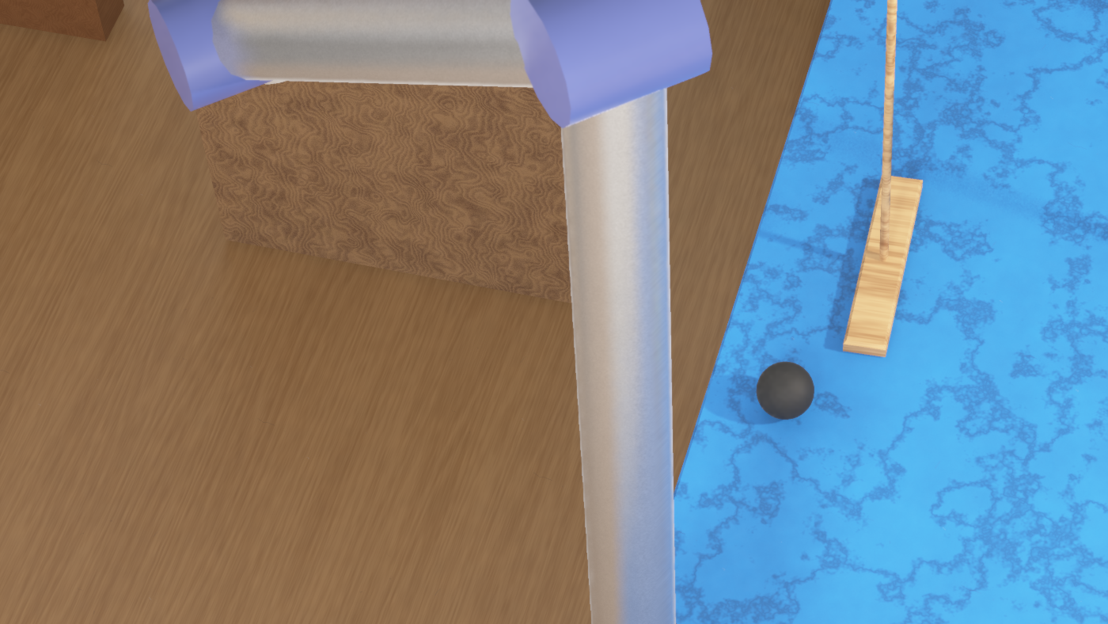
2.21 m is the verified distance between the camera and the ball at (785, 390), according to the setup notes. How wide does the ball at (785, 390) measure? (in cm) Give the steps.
Distance ≈ 221.0 cm (your figure)
Edges: (757, 390), (813, 390)
Size in the image = 813 - 757 = 56 px
Focal length ≈ 3010 px
True size = distance * size in the image / focal length = 221.0 * 56 / 3010 = 4.1 cm
